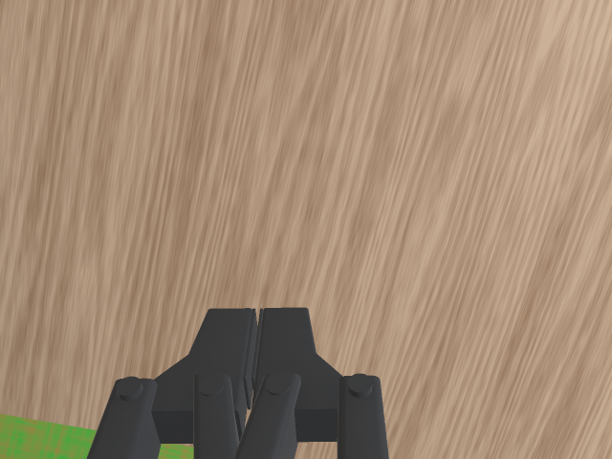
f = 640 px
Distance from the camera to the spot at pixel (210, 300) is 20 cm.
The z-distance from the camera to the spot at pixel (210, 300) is 20 cm.
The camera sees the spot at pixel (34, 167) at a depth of 18.7 cm.
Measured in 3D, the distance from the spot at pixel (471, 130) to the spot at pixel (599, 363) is 9.1 cm.
